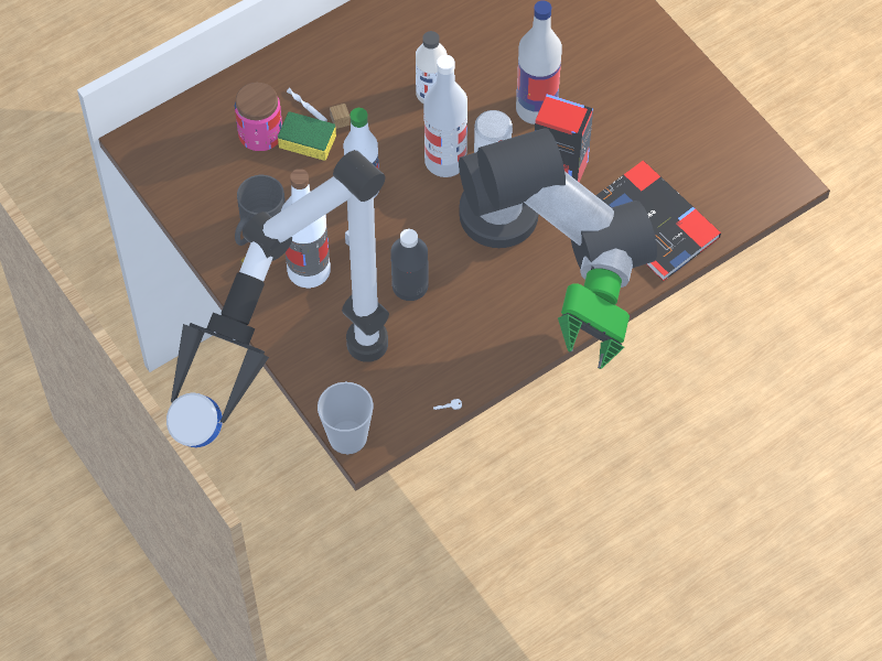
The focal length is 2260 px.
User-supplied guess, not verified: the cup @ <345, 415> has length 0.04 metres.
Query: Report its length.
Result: Around 0.12 metres.
